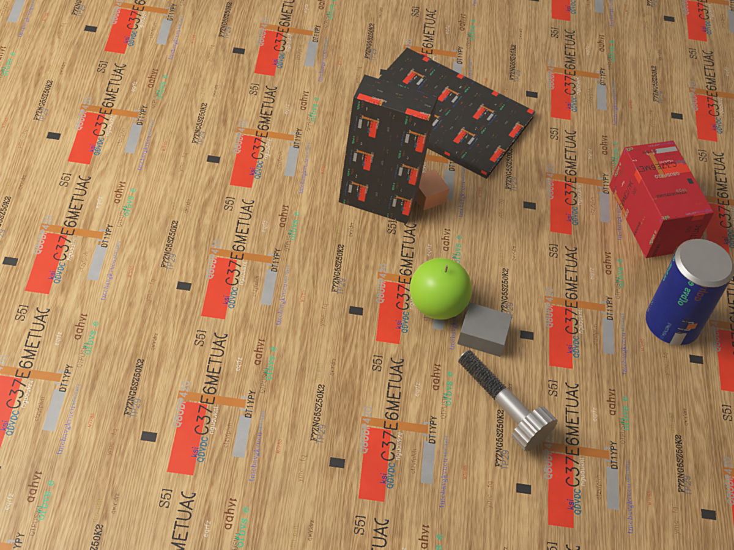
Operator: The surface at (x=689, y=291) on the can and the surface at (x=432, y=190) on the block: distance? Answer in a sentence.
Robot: Taking depth into account, the surface at (x=689, y=291) on the can and the surface at (x=432, y=190) on the block are 0.33 m apart.
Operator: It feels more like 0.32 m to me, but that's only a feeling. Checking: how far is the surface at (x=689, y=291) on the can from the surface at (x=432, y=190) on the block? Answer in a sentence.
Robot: A straight line from the surface at (x=689, y=291) on the can to the surface at (x=432, y=190) on the block would be 0.33 m long.
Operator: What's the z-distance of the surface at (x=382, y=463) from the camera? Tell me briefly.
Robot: The surface at (x=382, y=463) sits 1.3 m from the camera.
